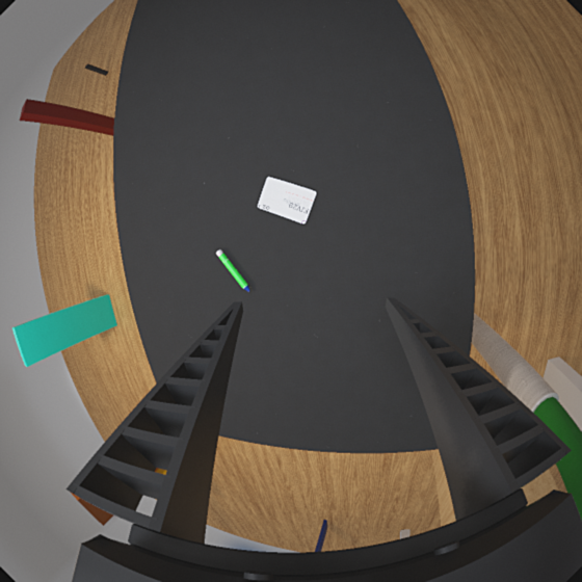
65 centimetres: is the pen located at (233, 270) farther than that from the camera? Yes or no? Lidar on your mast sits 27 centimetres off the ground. No
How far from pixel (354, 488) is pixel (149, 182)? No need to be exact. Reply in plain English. Measured point to point, pixel (149, 182) and pixel (354, 488) are 244 centimetres apart.
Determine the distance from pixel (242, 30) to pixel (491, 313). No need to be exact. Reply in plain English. The direct distance between pixel (242, 30) and pixel (491, 313) works out to 157 centimetres.
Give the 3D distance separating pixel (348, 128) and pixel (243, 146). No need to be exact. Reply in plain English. Measured in 3D, the distance from pixel (348, 128) to pixel (243, 146) is 18 centimetres.
